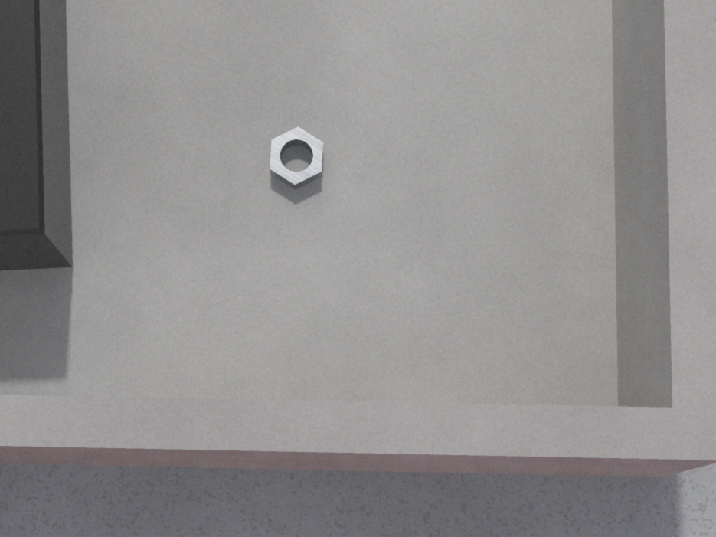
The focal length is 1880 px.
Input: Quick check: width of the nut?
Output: Around 1.3 cm.
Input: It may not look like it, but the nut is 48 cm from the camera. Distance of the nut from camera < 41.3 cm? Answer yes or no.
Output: No.
